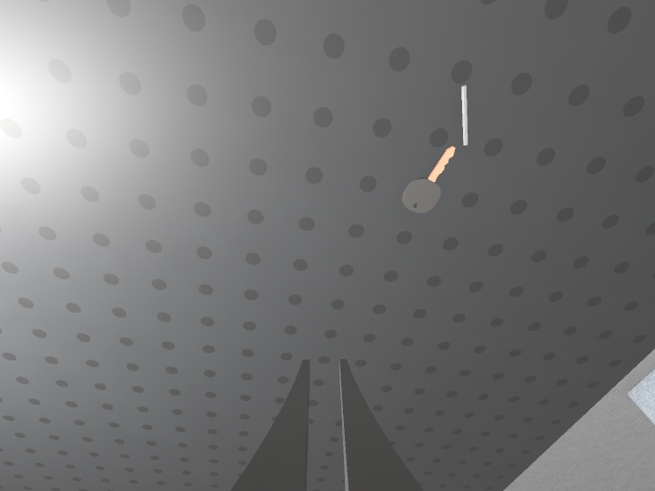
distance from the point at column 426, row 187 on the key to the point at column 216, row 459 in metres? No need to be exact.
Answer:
0.48m
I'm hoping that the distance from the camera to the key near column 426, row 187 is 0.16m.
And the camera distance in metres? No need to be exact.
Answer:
0.24m
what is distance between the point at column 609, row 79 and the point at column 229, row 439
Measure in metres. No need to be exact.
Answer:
0.54m
